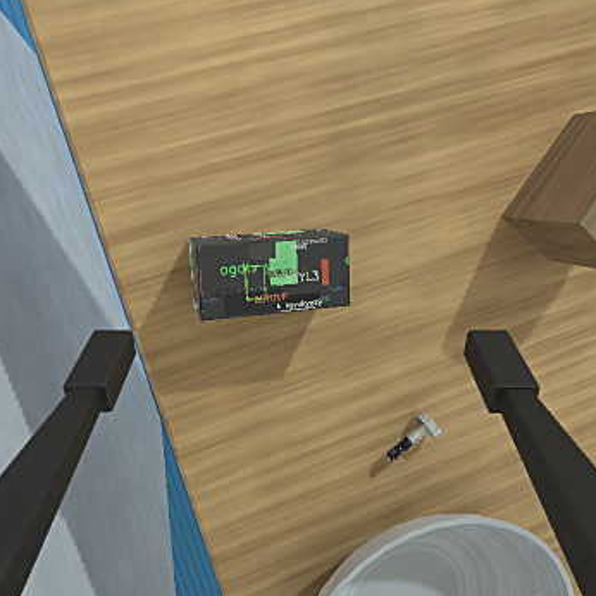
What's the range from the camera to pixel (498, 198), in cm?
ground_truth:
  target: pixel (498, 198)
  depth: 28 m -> It looks closer to 27.7 centimetres, so I'd double-check that 28 m.
